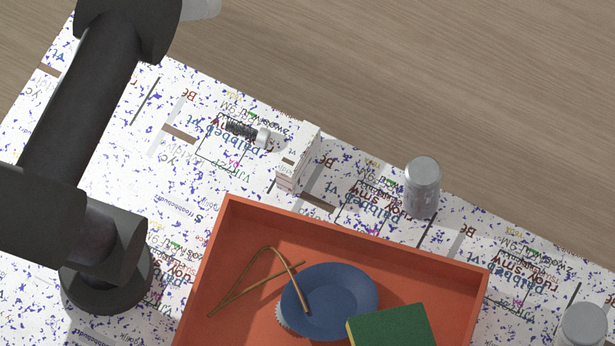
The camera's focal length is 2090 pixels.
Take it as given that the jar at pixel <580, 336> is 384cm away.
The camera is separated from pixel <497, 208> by 521cm.
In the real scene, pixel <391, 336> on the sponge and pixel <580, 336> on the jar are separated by 35cm, point to point.
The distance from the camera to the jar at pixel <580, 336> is 384cm.
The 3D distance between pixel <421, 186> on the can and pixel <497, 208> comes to 129cm.
